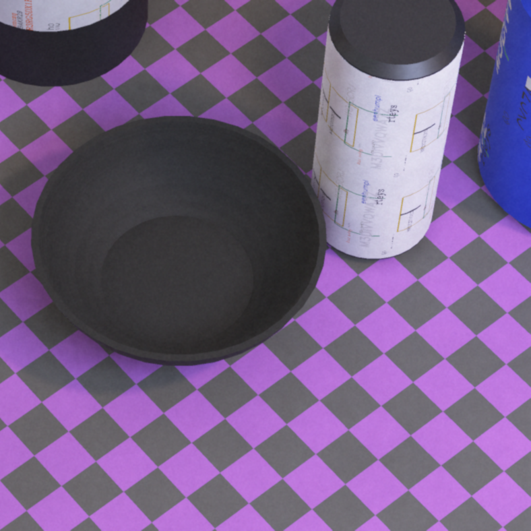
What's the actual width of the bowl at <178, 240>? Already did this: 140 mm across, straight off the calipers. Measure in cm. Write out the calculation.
True span ~ 14.0 cm (from the question)
No estimate is needed, so the answer is 14.0 cm.
